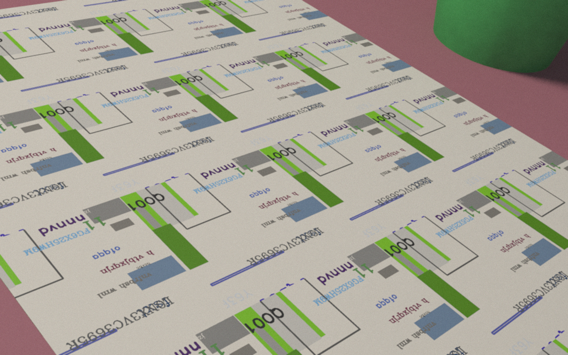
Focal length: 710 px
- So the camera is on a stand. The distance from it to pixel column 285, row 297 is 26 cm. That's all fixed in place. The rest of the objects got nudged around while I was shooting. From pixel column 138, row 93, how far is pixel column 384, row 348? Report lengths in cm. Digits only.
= 18.2
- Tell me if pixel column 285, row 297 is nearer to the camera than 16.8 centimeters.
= No.
